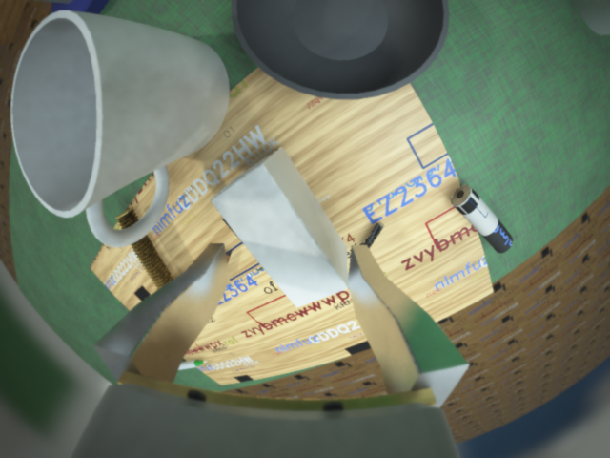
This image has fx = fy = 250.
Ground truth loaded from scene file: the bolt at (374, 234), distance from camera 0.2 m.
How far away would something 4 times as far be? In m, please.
0.8 m
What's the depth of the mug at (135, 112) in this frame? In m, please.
Approx. 0.081 m
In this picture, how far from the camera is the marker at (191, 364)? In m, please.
Approx. 0.344 m
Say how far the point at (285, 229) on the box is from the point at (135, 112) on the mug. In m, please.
Approx. 0.104 m
